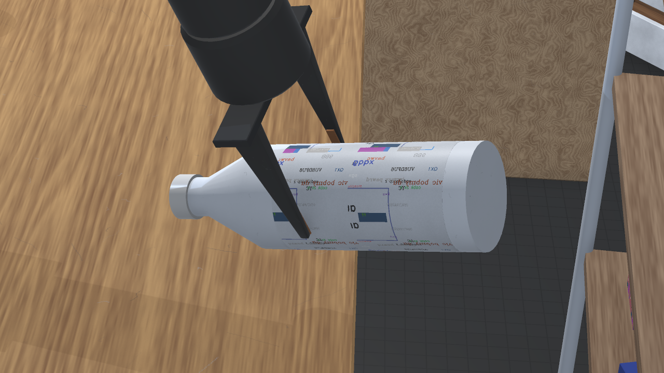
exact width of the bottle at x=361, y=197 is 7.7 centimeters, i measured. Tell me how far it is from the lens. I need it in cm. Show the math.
Real size = 7.7 cm (your figure)
Edge pixels: (337, 143), (337, 249)
Size in pixels = 249 - 143 = 106 px
Focal length ≈ 1610 px
Distance = focal length * real size / size in pixels = 1610 * 7.7 / 106 = 117.0 cm
